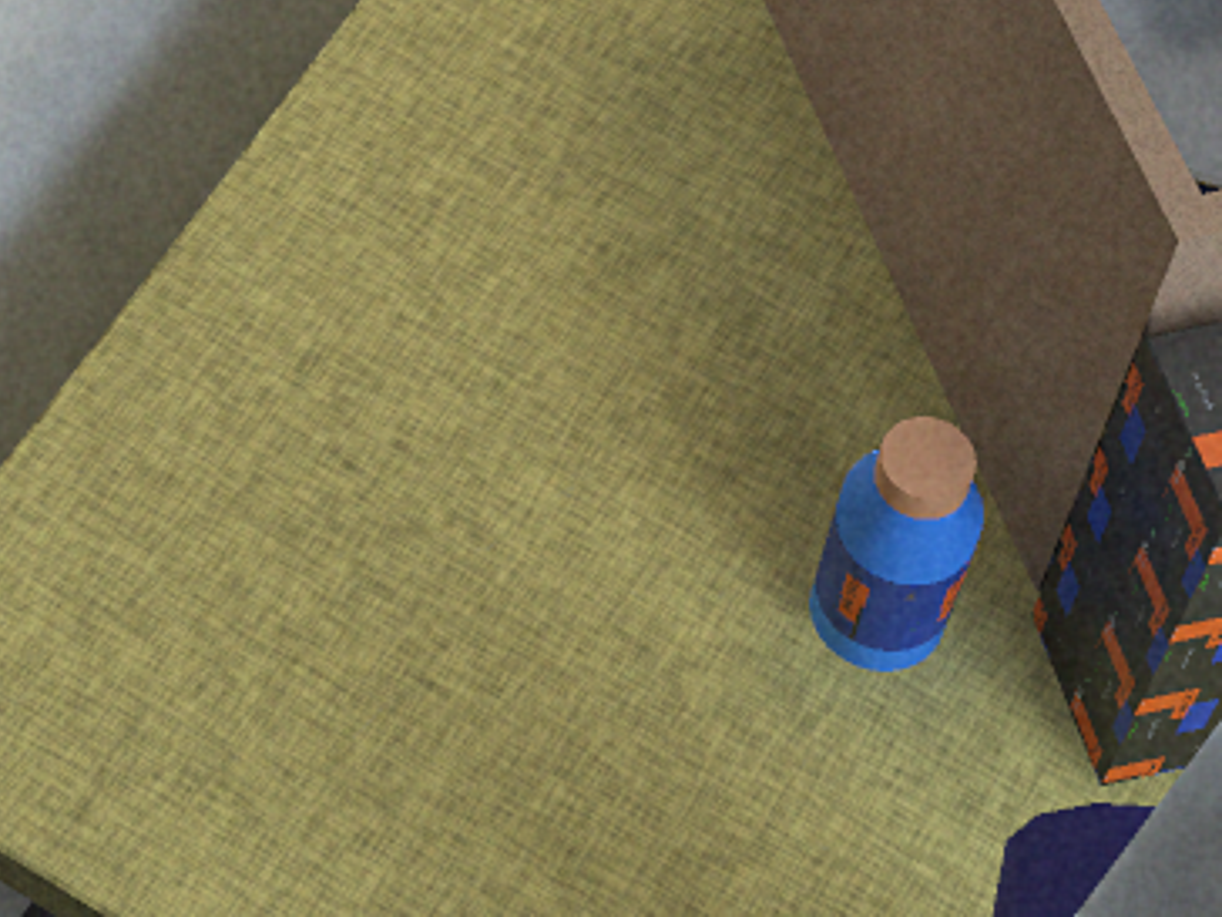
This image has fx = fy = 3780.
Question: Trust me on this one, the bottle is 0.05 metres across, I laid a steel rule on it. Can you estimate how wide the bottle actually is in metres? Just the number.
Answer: 0.05

